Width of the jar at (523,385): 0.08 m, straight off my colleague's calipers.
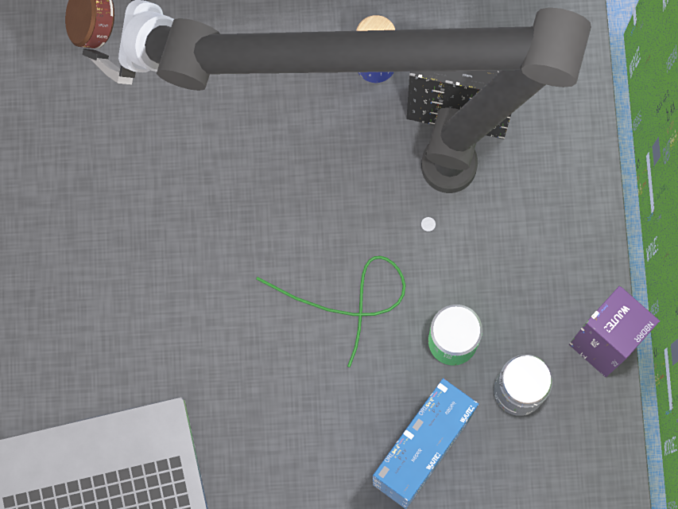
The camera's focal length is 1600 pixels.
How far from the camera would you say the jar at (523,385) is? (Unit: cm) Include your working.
Physical span = 8.0 cm (your figure)
Edge pixels: (504, 366), (541, 403)
Span in pixels = √((541 − 504)² + (403 − 366)²) = 52 px
Depth = focal length × physical span ÷ span in pixels = 1600 × 8.0 ÷ 52 = 246.2 cm
